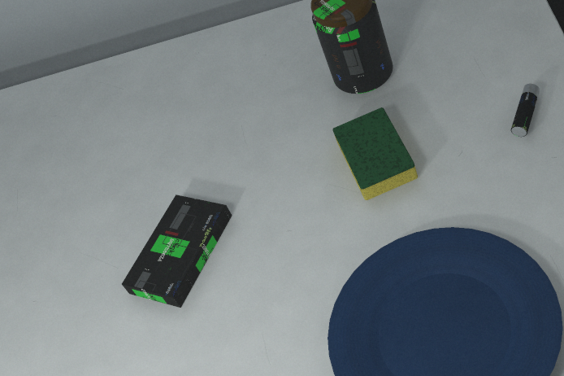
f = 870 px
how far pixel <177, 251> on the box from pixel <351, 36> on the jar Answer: roughly 12.1 in
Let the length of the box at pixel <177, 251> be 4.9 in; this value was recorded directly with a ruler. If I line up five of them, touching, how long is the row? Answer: 24.5 in
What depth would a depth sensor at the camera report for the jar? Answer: roughly 38.6 in
